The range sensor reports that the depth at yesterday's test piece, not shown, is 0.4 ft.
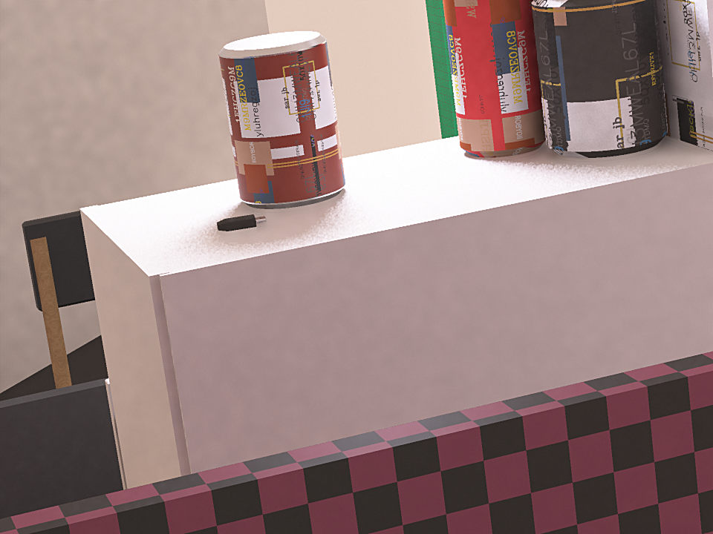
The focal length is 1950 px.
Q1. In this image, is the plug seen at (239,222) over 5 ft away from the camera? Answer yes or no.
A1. No

